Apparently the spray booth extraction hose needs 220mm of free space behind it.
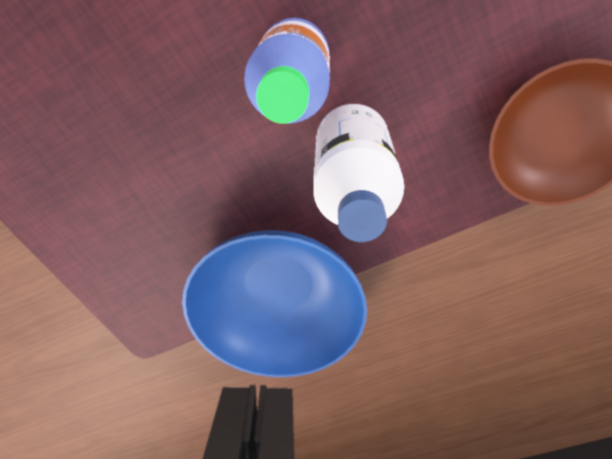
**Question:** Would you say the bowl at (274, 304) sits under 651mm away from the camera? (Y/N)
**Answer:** Y

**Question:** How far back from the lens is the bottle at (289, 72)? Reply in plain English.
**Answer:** Roughly 269mm.

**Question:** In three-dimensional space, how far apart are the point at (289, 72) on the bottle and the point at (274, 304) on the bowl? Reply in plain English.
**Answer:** That's roughly 289mm.

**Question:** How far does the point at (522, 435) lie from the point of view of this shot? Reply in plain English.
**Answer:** It's about 605mm away.

